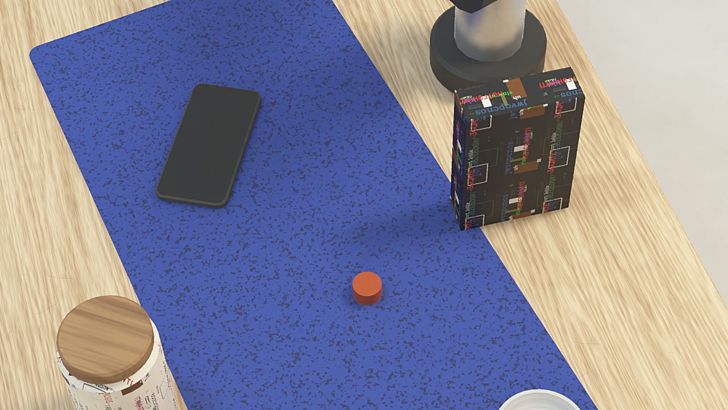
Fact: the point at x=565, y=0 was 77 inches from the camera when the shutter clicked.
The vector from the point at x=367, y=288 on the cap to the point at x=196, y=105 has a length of 9 inches.
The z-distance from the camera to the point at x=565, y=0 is 77 inches.
